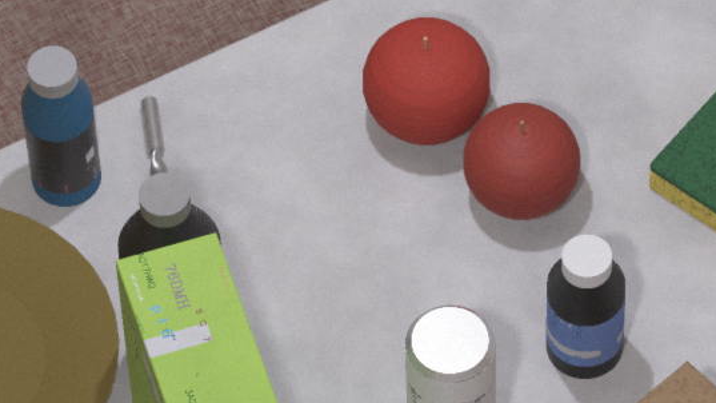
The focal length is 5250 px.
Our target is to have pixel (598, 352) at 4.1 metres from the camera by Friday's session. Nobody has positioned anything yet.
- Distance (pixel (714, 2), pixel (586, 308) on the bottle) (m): 0.3
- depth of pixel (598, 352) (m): 3.18
